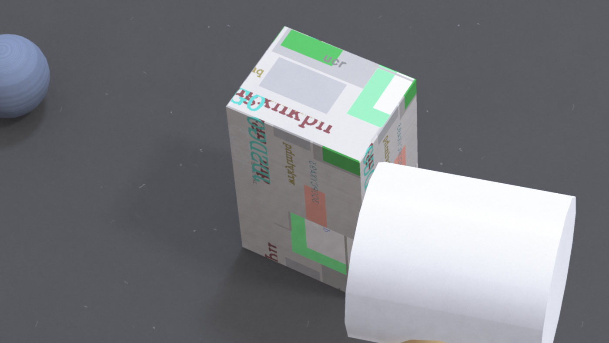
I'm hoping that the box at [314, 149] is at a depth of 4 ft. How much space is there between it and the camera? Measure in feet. 4.8 ft from the camera.
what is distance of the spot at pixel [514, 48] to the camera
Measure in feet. 5.6 ft or so.
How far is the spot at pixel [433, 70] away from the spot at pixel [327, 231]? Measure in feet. Around 0.7 ft.
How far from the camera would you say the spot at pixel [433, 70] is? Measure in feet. Depth: 5.5 ft.
